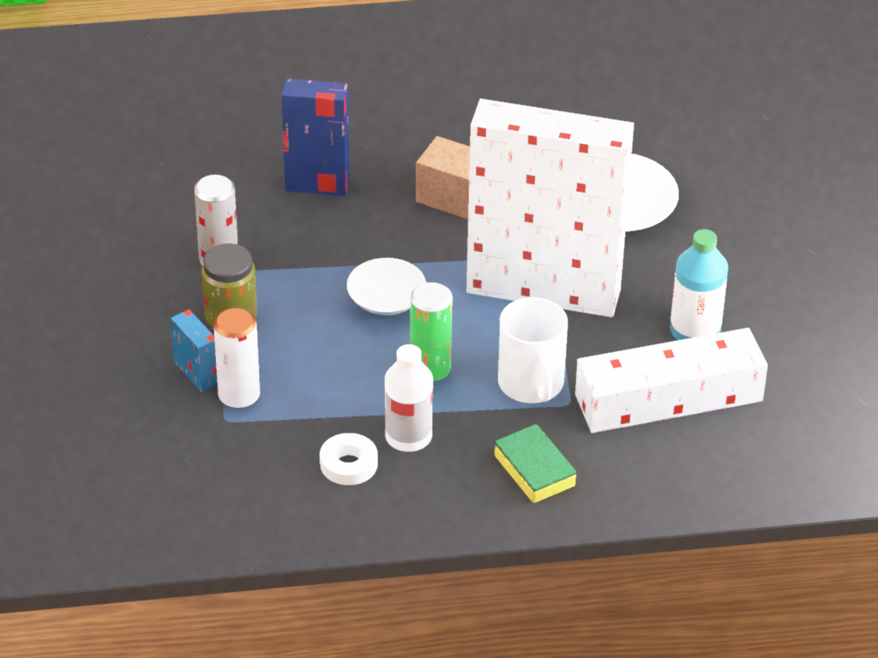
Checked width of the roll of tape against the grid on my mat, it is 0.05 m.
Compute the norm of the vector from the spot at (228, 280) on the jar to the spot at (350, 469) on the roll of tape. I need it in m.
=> 0.23 m
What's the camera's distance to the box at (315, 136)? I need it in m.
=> 2.64 m
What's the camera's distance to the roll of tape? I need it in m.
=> 2.4 m
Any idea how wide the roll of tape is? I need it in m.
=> 0.05 m
